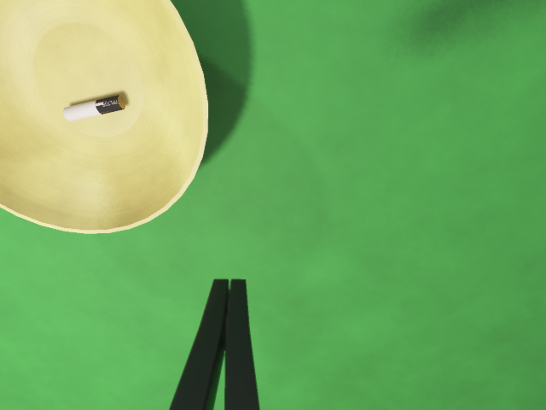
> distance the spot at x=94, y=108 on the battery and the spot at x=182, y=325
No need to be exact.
It's about 24 centimeters.
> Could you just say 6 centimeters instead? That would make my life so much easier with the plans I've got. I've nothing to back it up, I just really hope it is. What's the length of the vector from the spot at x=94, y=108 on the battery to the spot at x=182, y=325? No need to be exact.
About 24 centimeters, straight-line.
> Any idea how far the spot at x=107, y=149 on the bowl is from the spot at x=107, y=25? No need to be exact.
About 9 centimeters, straight-line.
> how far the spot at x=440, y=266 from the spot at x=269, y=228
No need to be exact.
It comes to 16 centimeters.
